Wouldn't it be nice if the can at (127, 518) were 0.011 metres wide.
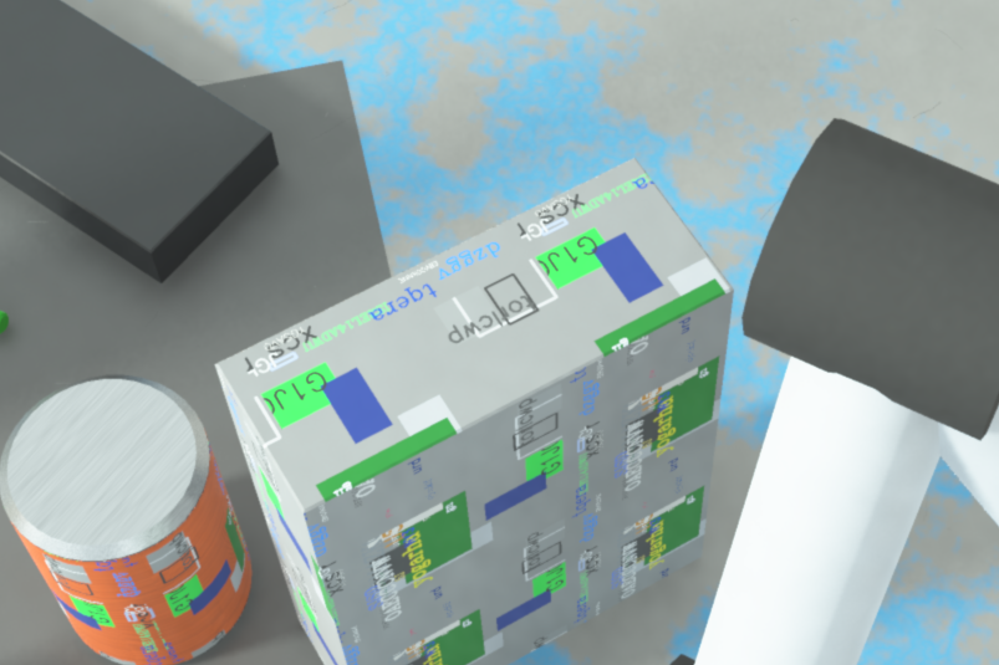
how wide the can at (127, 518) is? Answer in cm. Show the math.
Depth: about 70.6 cm
Edges: (38, 567), (220, 476)
Size in pixels = sqrt((220 - 38)^2 + (567 - 476)^2) = 203 px
Focal length: about 2000 px
Physical size = depth * size in pixels / focal length = 70.6 * 203 / 2000 = 7.2 cm
